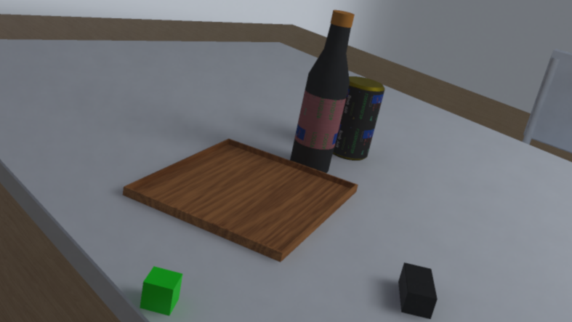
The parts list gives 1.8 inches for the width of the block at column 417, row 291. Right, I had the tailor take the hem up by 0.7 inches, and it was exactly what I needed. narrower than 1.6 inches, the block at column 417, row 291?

No.

